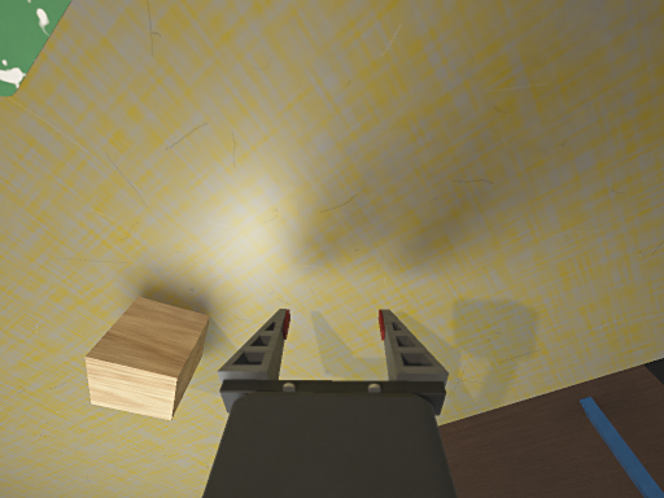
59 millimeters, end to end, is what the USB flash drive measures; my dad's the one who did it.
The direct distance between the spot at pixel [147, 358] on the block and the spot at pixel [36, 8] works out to 171 millimeters.
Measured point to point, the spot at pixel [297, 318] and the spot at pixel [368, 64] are 158 millimeters apart.
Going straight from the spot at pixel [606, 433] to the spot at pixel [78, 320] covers 1912 millimeters.
